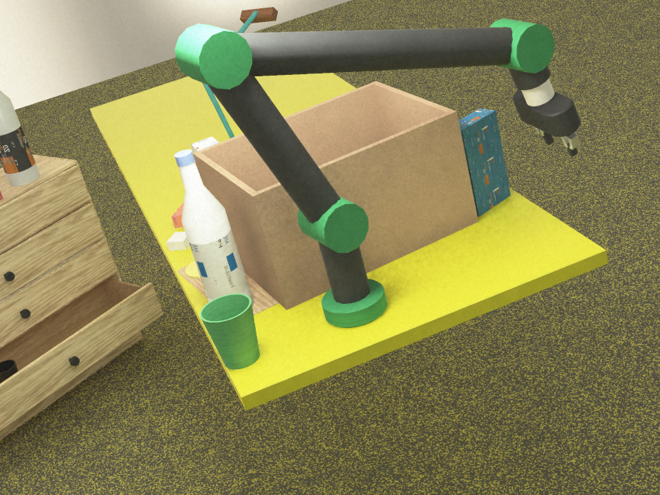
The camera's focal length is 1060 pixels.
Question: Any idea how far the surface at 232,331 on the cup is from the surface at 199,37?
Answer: approx. 0.46 meters

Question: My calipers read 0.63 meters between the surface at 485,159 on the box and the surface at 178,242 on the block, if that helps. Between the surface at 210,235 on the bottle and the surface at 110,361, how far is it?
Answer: approx. 1.59 meters

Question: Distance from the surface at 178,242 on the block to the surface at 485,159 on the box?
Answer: 0.63 meters

